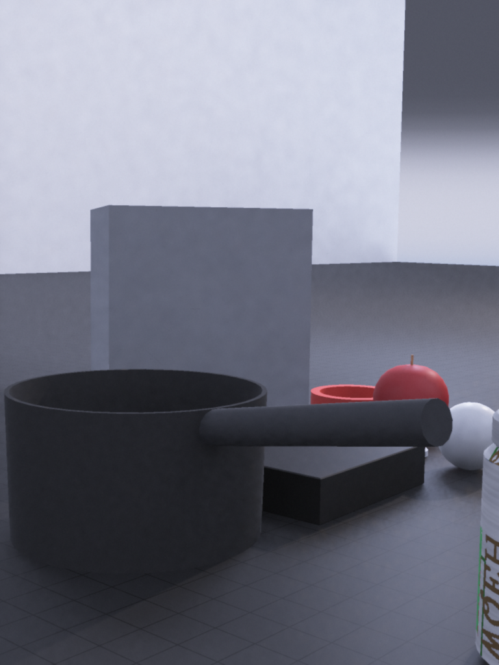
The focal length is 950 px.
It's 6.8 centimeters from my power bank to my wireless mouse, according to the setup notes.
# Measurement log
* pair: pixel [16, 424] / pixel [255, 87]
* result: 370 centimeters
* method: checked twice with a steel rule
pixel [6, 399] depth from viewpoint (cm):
48.3
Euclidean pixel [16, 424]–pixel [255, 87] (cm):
370
